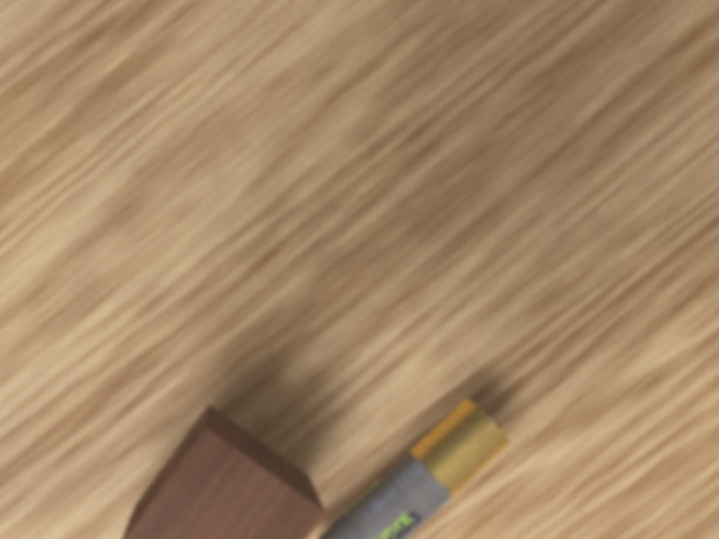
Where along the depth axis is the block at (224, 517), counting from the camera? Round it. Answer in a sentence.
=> The camera depth at the block at (224, 517) is 21 cm.
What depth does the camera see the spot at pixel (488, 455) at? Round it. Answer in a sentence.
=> The range from the camera to the spot at pixel (488, 455) is 25 cm.
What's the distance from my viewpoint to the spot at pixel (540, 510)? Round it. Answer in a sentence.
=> Seen from the camera, the spot at pixel (540, 510) lies at a depth of 28 cm.
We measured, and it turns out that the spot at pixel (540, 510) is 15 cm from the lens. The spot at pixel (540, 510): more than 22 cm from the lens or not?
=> no
